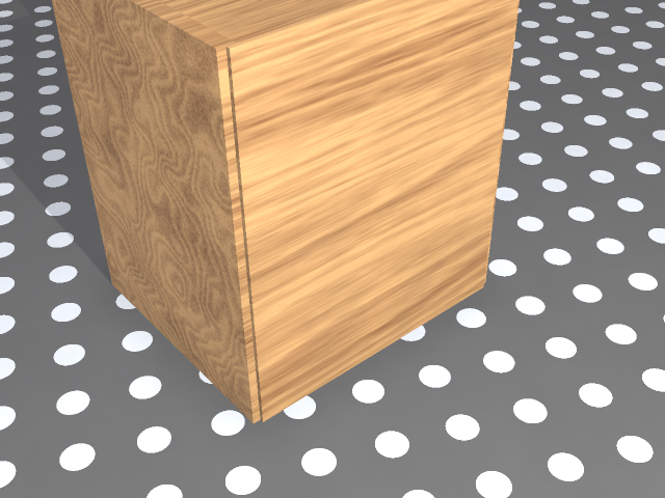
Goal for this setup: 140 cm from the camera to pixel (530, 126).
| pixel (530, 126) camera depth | 101 cm |
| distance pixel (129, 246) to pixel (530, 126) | 51 cm |
